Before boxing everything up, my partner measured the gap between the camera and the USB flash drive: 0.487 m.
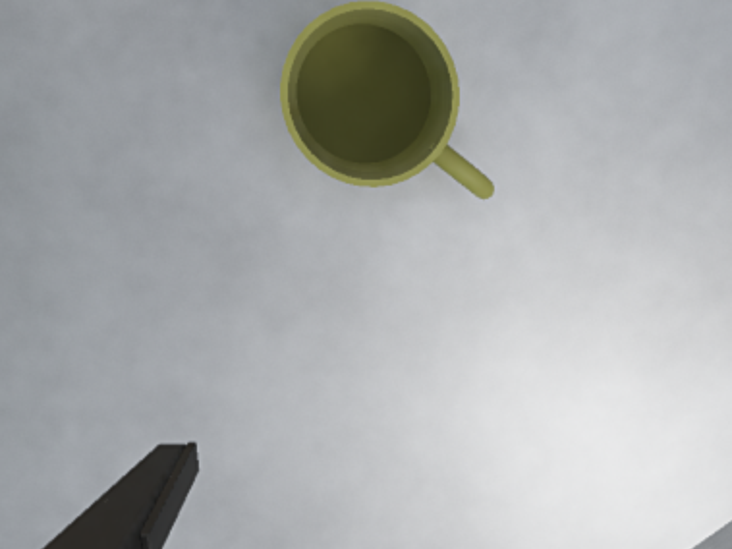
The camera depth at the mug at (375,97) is 0.398 m.
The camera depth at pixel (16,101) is 0.397 m.
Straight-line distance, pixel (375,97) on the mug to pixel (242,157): 0.074 m.
